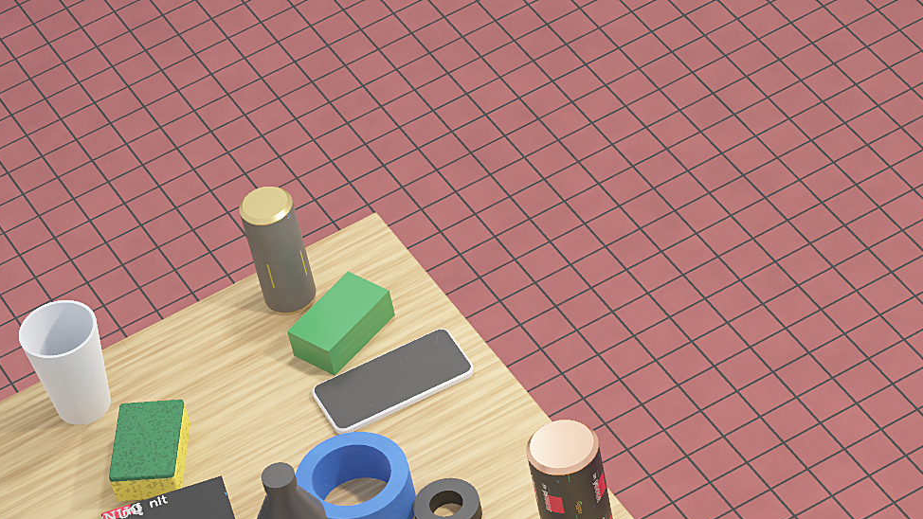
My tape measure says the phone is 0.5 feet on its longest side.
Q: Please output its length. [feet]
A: 0.5
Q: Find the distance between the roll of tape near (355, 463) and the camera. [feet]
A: 10.7
